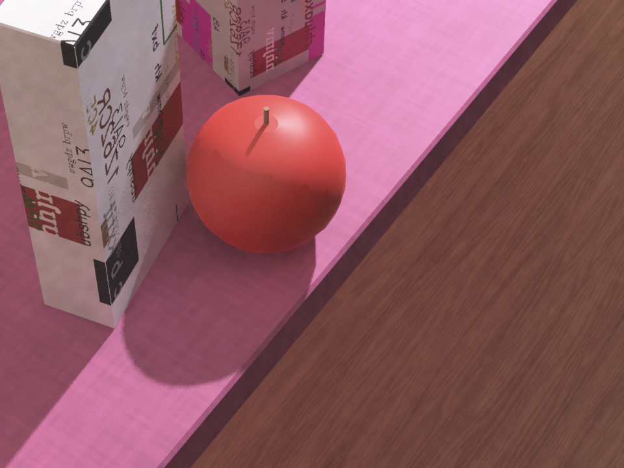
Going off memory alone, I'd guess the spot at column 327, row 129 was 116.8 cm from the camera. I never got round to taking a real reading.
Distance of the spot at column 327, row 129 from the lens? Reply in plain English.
Somewhere near 70.4 cm.
